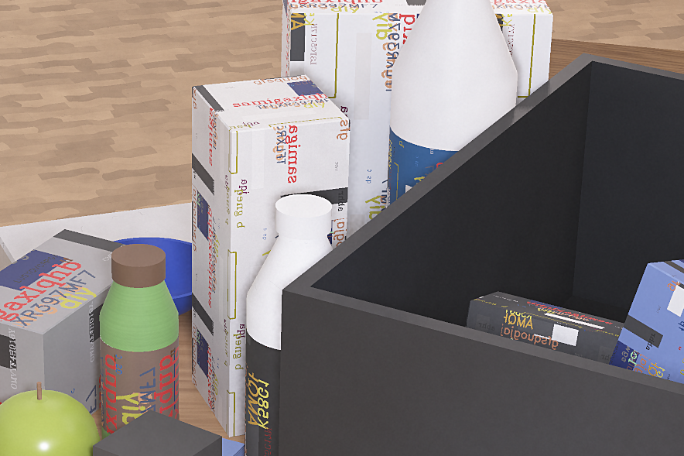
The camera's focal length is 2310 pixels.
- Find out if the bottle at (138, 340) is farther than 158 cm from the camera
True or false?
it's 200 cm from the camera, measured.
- True
